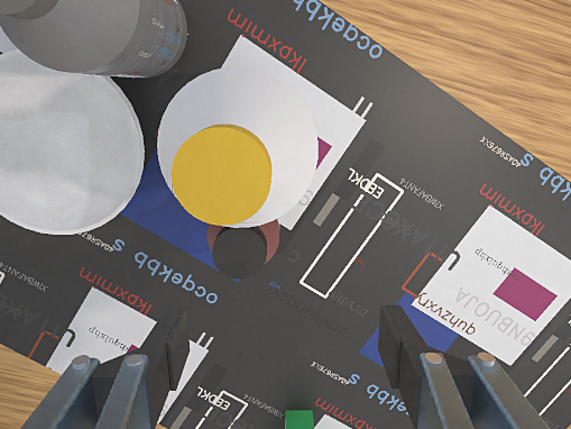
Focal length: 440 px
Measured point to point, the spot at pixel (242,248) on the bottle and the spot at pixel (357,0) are 18.7 cm apart.
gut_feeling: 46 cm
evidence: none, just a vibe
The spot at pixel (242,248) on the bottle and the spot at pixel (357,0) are 18.7 cm apart.
